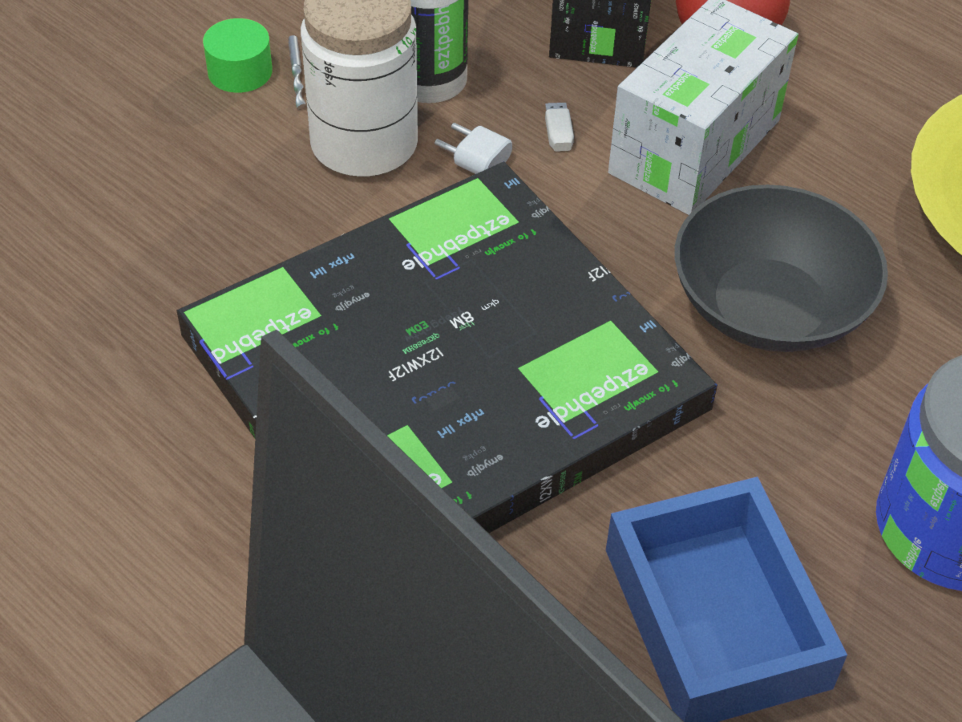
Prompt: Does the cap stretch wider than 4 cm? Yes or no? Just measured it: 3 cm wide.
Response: No

